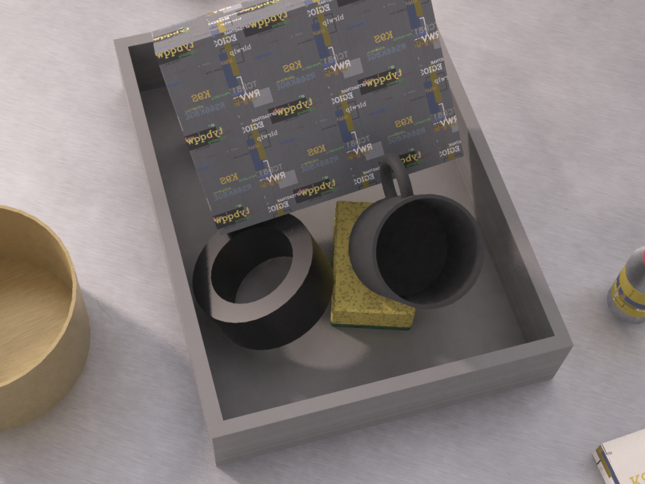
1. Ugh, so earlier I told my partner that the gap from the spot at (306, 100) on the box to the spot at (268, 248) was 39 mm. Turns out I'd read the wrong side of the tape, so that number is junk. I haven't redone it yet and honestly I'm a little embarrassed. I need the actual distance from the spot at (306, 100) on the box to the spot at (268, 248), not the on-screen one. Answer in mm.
148 mm.
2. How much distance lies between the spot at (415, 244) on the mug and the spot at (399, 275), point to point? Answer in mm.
30 mm.
